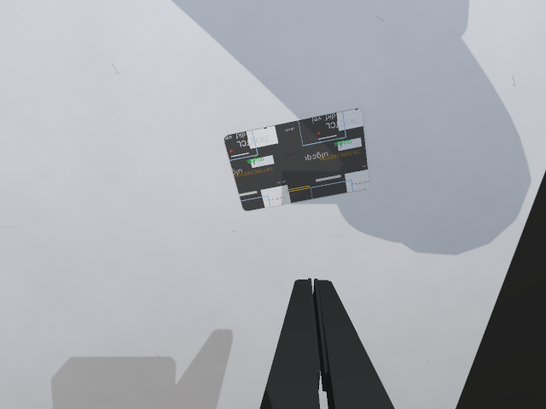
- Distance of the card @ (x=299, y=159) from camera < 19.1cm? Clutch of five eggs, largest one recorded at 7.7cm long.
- no
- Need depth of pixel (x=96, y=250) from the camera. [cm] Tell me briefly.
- It's roughly 27.1cm from the lens.
